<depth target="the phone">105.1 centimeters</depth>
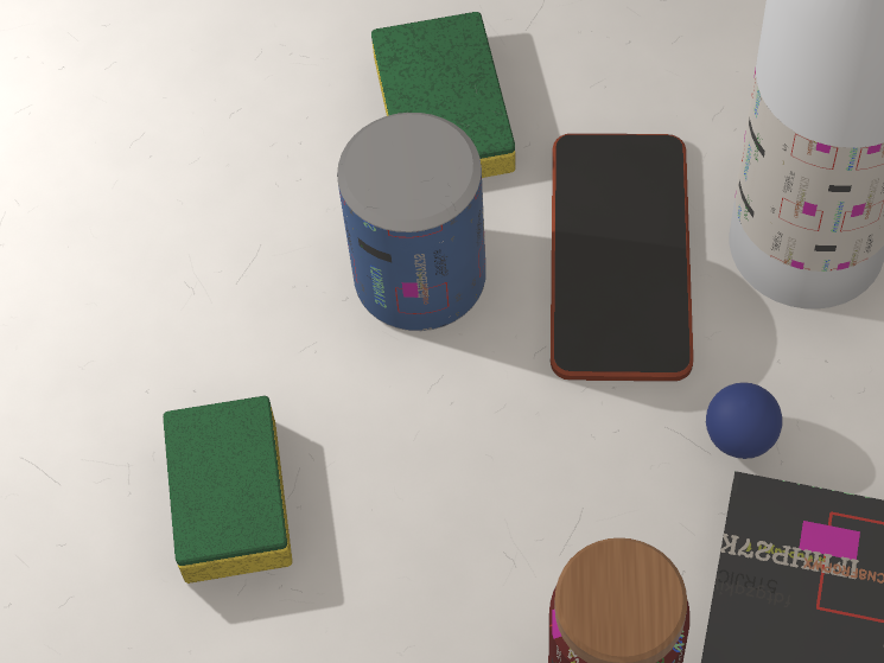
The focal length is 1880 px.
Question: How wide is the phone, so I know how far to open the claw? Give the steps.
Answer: Depth ≈ 105.1 cm (from the question)
Edge pixels: (552, 257), (689, 257)
Size in the image = 689 - 552 = 137 px
Physical size = depth × size in the image / focal length = 105.1 × 137 / 1880 = 7.7 cm
